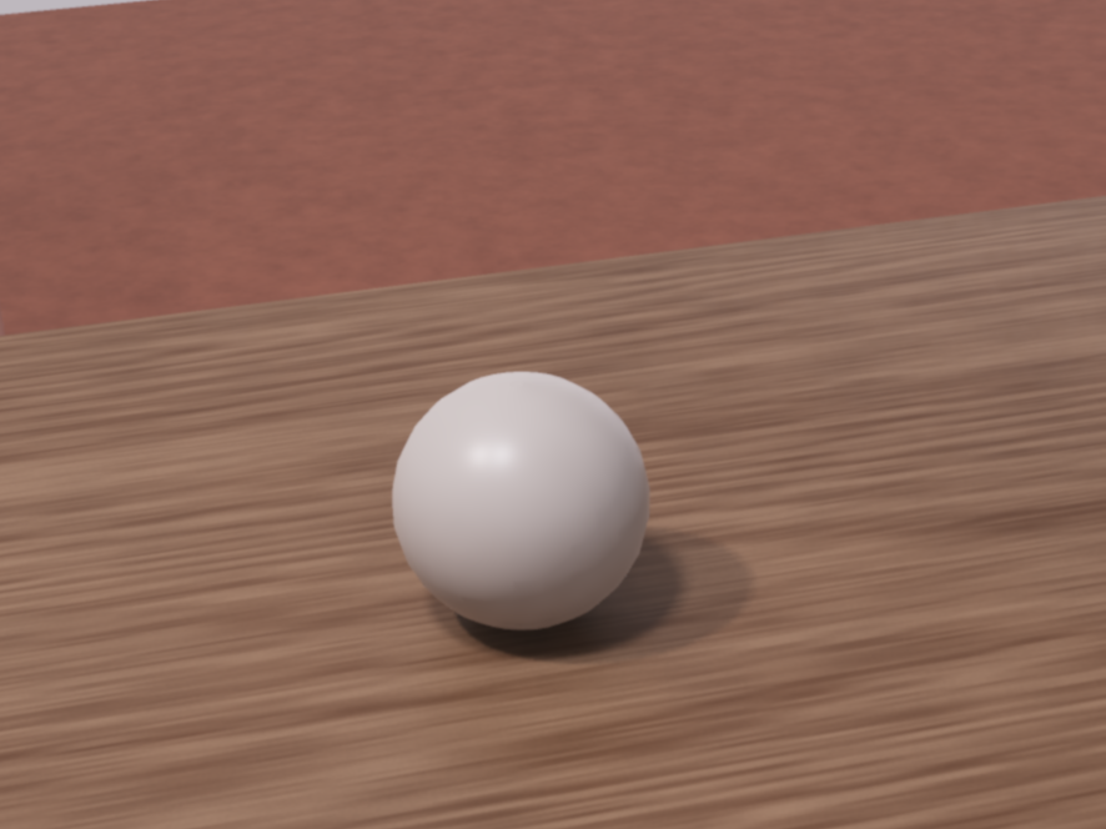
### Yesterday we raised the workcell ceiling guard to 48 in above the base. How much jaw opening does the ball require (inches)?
The width across the ball works out to 1.8 in.

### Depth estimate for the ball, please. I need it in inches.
Relative to the camera, the ball sits at a depth of 13.1 in.

